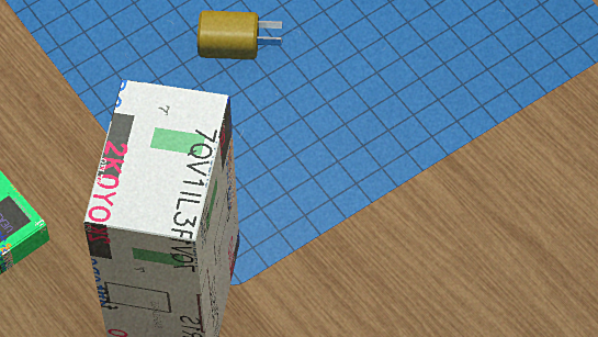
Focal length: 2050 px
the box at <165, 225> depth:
1116 millimetres
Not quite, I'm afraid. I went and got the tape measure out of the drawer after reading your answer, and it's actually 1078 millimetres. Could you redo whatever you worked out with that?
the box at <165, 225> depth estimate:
1078 millimetres
